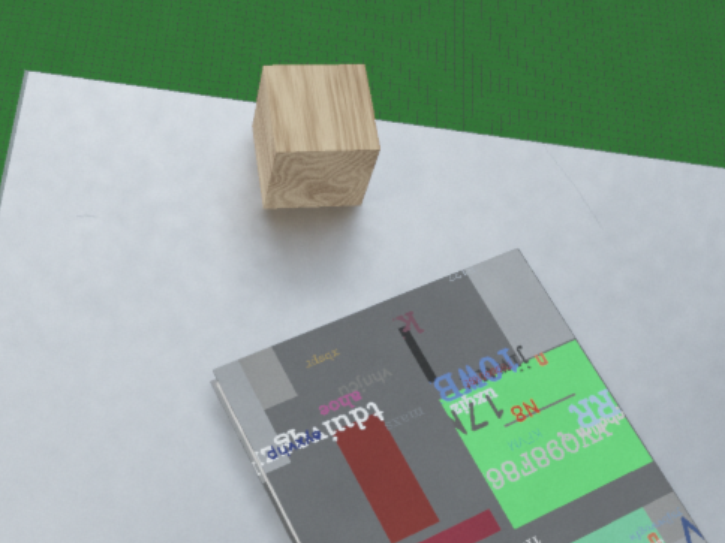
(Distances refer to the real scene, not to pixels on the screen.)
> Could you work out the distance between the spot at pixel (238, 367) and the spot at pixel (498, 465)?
around 3.9 in
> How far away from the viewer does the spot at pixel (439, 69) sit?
around 69.8 in
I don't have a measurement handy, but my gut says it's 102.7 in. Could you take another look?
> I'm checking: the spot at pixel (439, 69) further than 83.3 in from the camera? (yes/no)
no
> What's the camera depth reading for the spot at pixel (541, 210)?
around 21.2 in
